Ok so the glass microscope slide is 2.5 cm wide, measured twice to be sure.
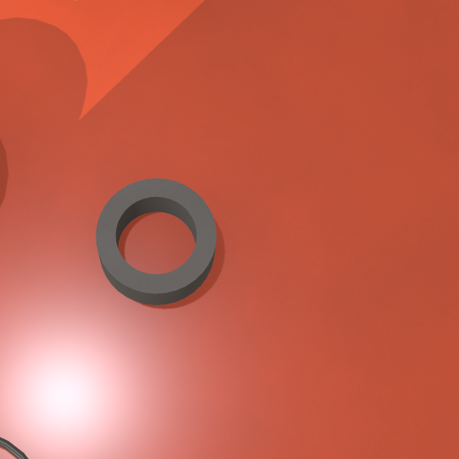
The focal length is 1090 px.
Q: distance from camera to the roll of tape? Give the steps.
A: Actual size ≈ 4.7 cm
Opposite edges: (96, 241), (215, 241)
Size in pixels = 215 − 96 = 119 px
Depth = focal length × actual size / size in pixels = 1090 × 4.7 / 119 = 43.1 cm
